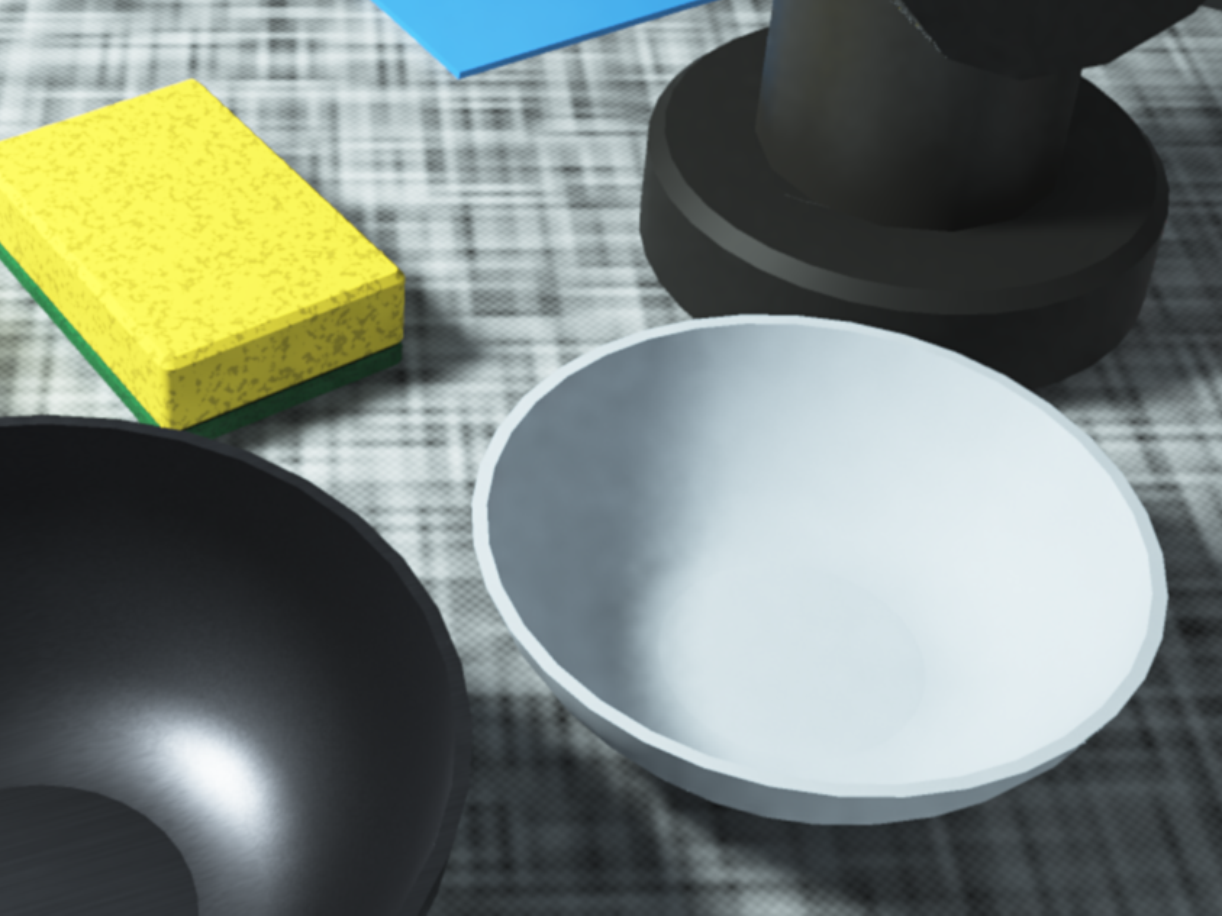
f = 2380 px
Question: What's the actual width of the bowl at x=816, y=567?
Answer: 13.8 centimeters

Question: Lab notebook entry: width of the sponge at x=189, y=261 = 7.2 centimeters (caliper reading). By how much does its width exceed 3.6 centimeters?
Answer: 3.6 centimeters

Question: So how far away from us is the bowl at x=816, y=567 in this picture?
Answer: 53.6 centimeters

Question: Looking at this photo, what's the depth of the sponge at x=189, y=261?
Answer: 58 centimeters

